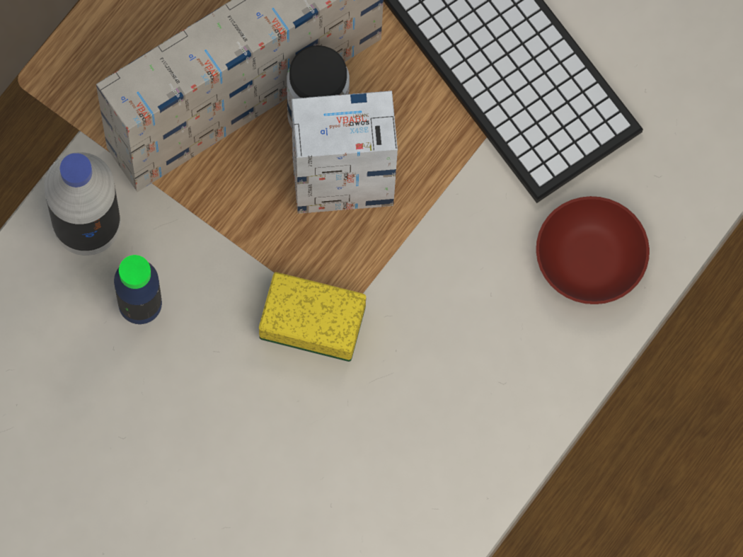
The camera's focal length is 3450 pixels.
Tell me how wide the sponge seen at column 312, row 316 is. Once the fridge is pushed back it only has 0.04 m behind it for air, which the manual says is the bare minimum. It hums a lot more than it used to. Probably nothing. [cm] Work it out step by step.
Depth ≈ 335.6 cm
Edge pixels: (304, 349), (320, 283)
Size in pixels = √((320 - 304)² + (349 - 283)²) = 68 px
Real size = depth · size in pixels / focal length = 335.6 · 68 / 3450 = 6.6 cm
